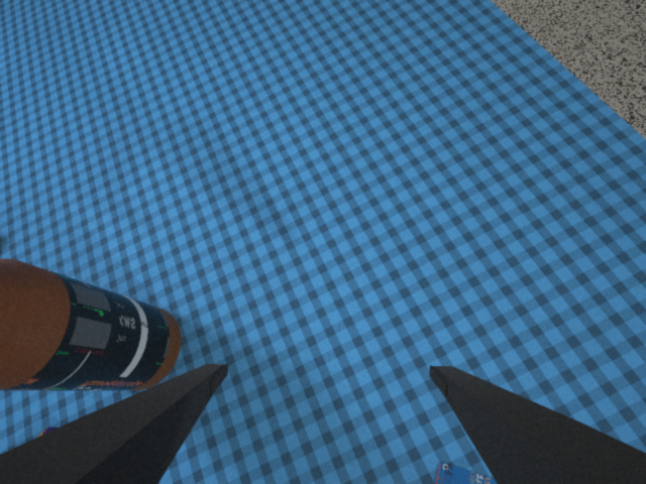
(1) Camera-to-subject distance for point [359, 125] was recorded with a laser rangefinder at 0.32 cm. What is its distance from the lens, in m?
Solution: I think there's been a mix-up: it looks like 0.319 m, not 0.32 cm.
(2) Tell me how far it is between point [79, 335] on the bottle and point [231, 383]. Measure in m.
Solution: 0.106 m
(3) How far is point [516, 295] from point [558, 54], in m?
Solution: 1.395 m
